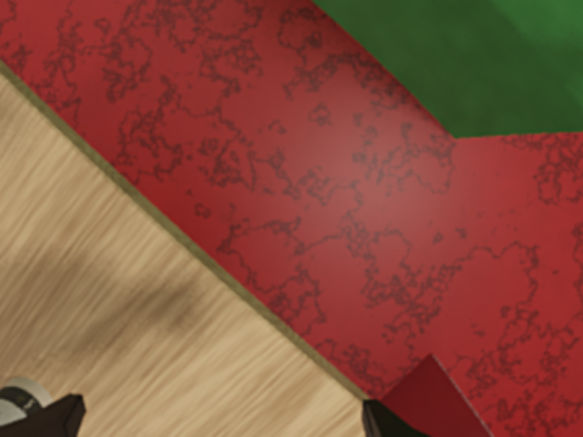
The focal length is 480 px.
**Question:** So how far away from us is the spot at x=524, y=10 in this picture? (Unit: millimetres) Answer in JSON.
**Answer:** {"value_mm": 383}

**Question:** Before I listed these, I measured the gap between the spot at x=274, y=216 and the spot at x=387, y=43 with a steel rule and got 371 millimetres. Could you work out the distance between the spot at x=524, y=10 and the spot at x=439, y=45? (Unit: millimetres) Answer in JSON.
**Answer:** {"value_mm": 218}

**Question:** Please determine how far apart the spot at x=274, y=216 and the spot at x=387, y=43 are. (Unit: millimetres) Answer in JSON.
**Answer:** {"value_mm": 371}

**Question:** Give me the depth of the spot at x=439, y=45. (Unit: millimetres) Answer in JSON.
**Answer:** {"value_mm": 597}

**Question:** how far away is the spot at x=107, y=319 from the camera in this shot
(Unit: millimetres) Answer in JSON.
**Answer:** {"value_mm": 289}

